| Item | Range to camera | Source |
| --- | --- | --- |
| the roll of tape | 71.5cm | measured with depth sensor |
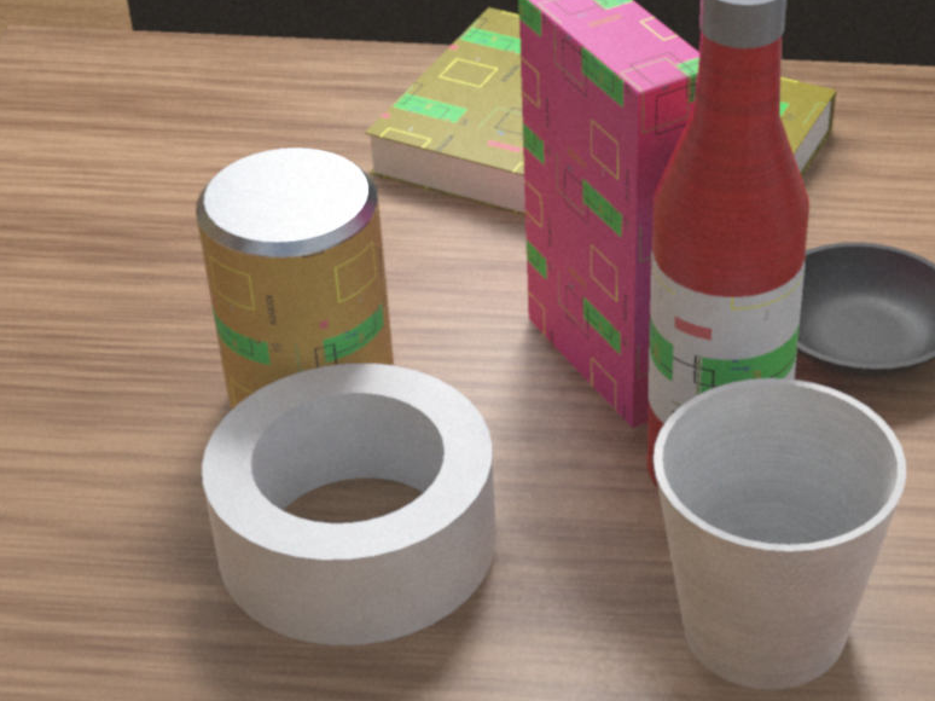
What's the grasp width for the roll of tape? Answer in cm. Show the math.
Depth ≈ 71.5 cm, as given
Endpoints: (210, 522), (493, 486)
Apparent size = sqrt((493 - 210)^2 + (522 - 486)^2) = 285 px
Focal length ≈ 1850 px
Real size = depth * apparent size / focal length = 71.5 * 285 / 1850 = 11.0 cm
